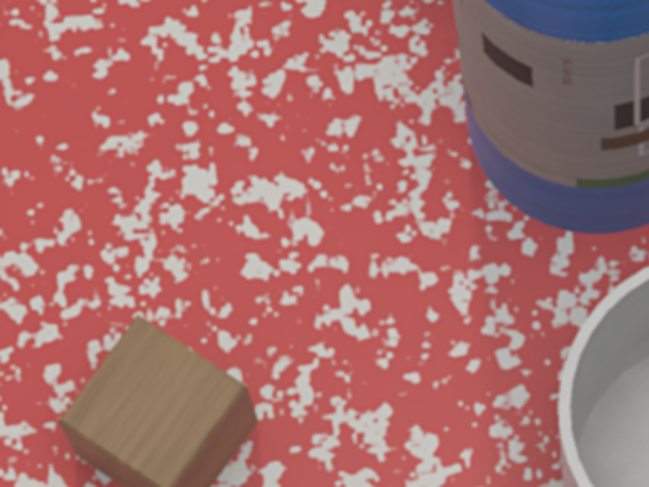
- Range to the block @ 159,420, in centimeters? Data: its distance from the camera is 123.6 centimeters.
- 123.6 centimeters
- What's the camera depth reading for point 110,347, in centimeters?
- About 129.2 centimeters
